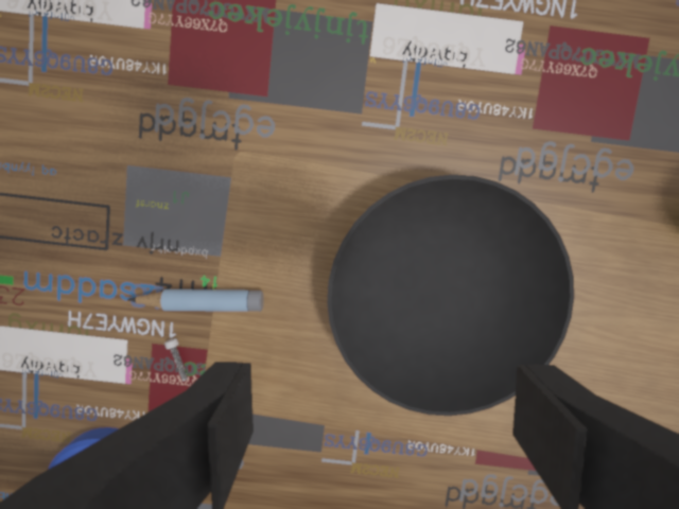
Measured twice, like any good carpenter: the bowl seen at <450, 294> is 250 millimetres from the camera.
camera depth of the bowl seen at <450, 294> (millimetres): 250
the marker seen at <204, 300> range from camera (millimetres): 241
